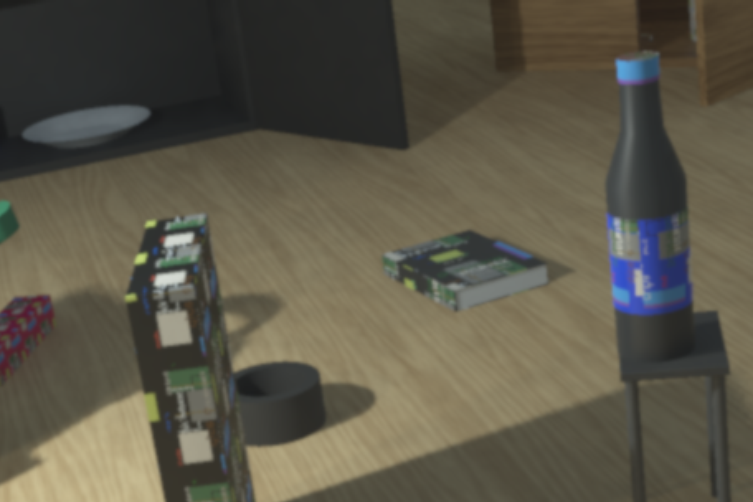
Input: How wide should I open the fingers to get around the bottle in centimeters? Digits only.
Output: 6
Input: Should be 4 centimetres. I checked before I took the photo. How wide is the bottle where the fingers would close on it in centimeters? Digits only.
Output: 4
